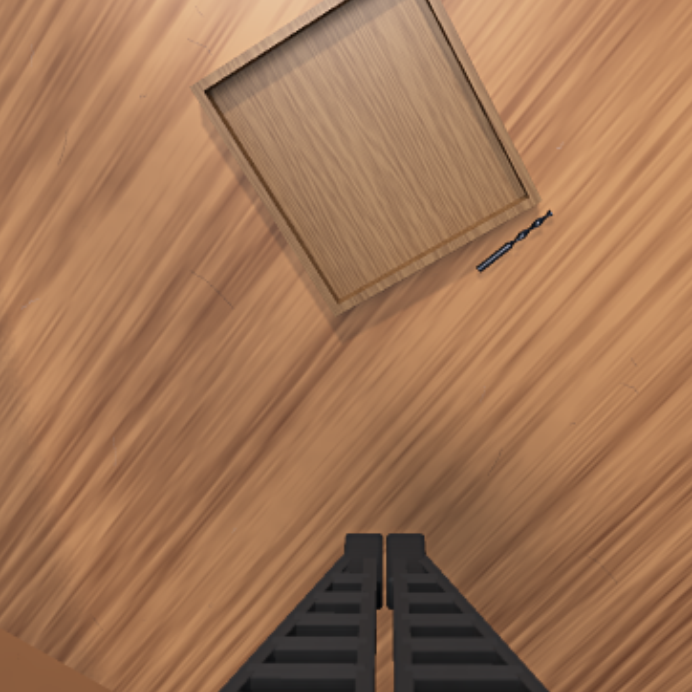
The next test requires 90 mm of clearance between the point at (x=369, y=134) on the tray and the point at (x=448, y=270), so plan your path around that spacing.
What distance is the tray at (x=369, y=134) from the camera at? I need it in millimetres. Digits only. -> 357
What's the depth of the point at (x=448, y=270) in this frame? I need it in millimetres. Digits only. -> 385
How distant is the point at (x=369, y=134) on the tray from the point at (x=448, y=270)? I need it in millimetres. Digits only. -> 92
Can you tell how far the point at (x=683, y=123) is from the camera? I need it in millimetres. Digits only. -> 348
